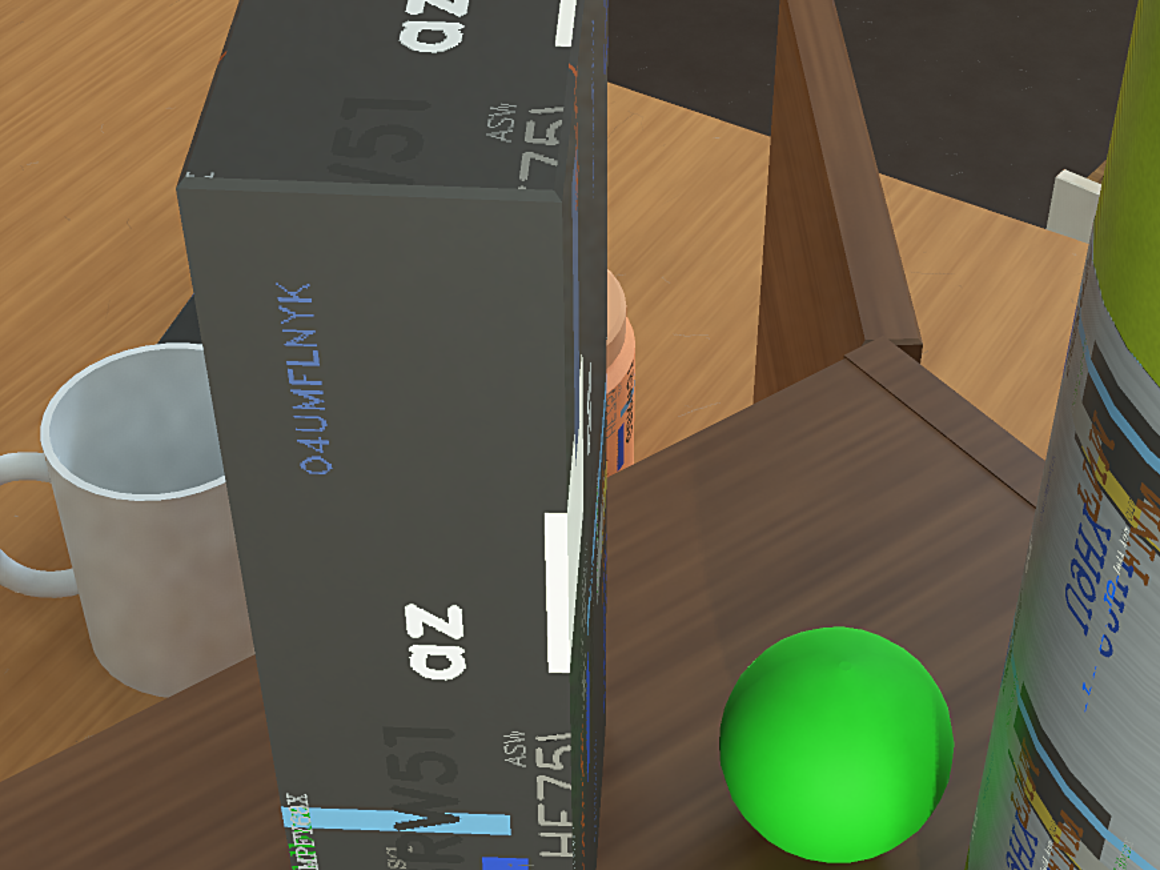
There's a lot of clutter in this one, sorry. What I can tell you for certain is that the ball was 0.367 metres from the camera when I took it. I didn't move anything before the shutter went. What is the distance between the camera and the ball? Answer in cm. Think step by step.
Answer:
Distance ~ 36.7 cm, as given
No estimate is needed, so the answer is 36.7 cm.
